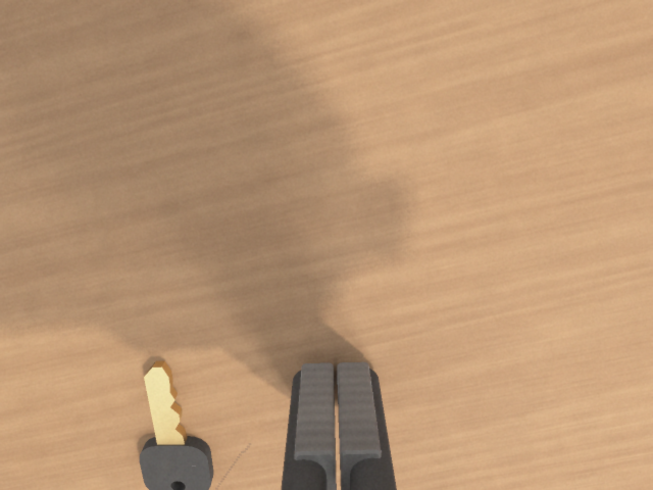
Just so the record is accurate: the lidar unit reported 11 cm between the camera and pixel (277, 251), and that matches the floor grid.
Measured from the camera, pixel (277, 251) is 11 cm away.
